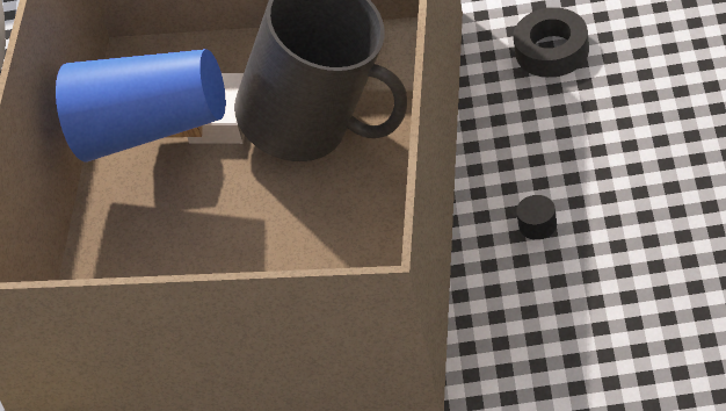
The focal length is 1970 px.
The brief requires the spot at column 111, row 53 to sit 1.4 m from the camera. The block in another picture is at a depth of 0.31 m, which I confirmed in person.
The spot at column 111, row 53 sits 1.62 m from the camera.
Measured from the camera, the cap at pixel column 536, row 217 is 1.42 m away.
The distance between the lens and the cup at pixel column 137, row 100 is 1.42 m.
